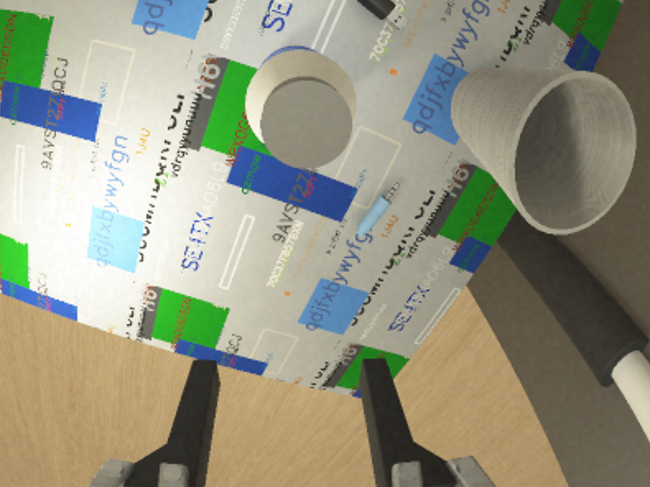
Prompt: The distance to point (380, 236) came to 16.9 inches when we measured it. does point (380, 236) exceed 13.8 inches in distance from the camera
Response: yes

